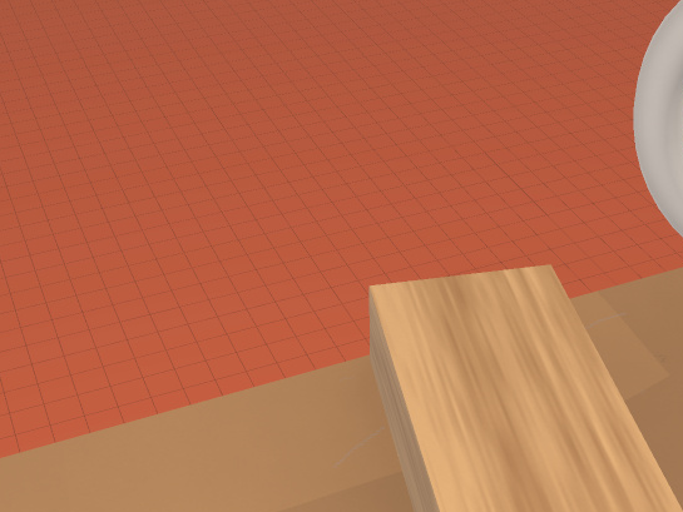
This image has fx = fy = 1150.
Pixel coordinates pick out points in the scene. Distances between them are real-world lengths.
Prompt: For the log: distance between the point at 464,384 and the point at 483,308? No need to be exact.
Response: around 1 inch

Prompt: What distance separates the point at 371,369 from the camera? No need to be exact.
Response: around 9 inches

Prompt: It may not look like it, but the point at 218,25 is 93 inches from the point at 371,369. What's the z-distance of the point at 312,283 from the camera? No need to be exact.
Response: around 69 inches

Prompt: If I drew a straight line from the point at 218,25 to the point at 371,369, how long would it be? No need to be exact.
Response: 93 inches

